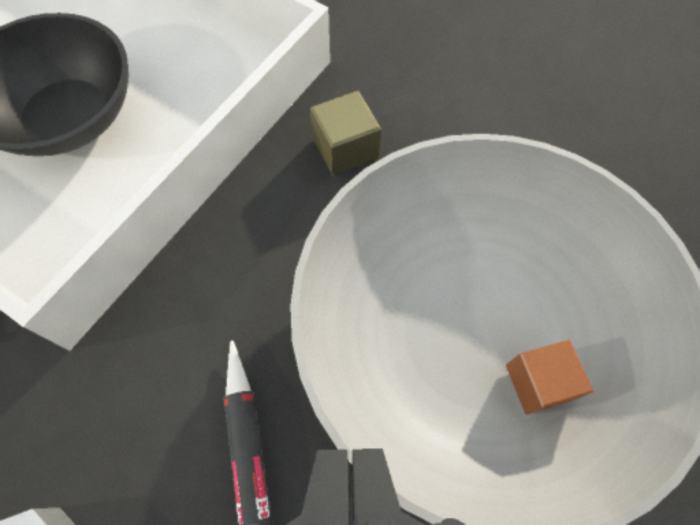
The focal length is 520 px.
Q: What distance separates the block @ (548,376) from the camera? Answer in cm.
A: about 20.4cm
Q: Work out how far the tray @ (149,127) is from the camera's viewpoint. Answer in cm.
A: about 28.2cm
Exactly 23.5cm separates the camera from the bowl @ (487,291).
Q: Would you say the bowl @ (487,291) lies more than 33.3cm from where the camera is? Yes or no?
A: no
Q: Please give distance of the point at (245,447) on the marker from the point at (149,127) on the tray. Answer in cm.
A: about 17.1cm
